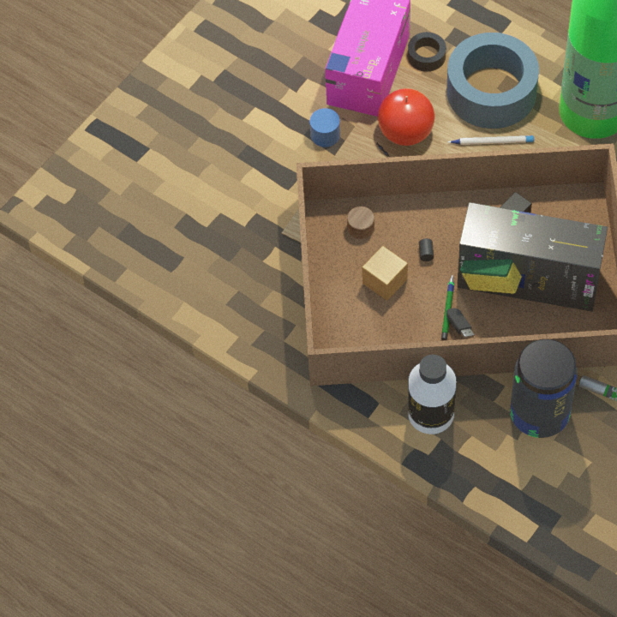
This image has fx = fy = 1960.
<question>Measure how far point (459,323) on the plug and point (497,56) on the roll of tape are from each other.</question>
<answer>Around 0.39 m.</answer>
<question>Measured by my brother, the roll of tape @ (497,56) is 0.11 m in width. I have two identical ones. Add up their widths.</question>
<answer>That would be 0.22 m.</answer>
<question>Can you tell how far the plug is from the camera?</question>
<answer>The depth is 2.24 m.</answer>
